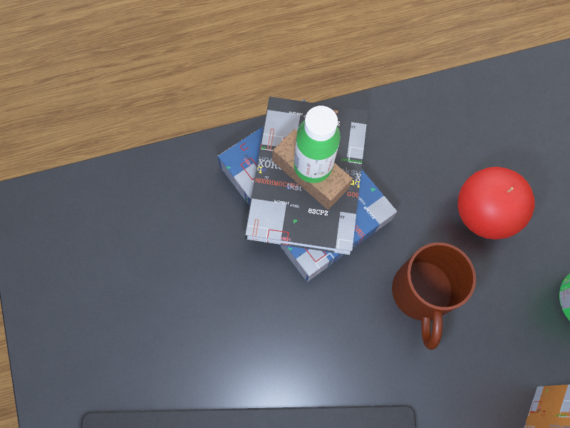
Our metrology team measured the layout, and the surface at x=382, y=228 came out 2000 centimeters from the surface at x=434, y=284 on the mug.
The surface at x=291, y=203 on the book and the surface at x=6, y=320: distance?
About 34.9 centimeters
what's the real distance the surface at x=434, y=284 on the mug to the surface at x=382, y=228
2000 centimeters can't be right. It looks like about 8.9 centimeters.
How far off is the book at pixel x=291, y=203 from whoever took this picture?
About 65.3 centimeters
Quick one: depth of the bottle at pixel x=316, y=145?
About 54.7 centimeters
